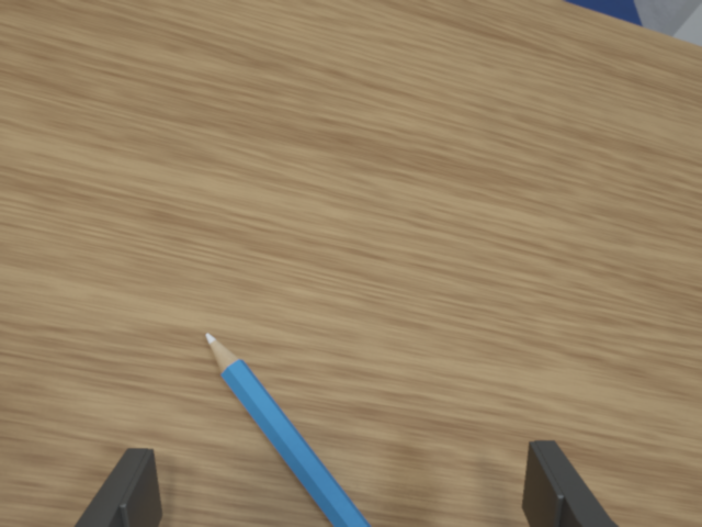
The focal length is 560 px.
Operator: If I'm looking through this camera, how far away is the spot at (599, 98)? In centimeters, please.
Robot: 32.1
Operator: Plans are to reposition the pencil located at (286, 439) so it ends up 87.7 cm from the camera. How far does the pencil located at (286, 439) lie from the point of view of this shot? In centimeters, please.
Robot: 16.5
